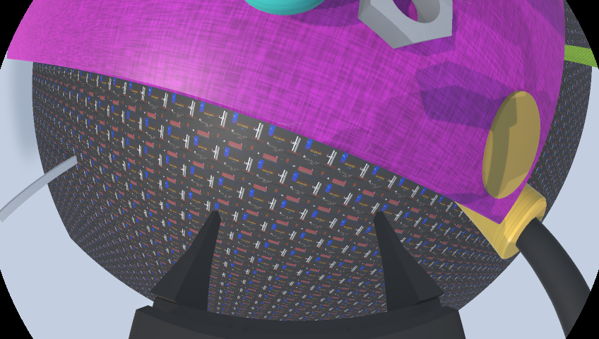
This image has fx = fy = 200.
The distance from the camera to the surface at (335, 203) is 1231 mm.
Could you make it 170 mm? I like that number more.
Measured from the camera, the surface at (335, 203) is 1231 mm away.
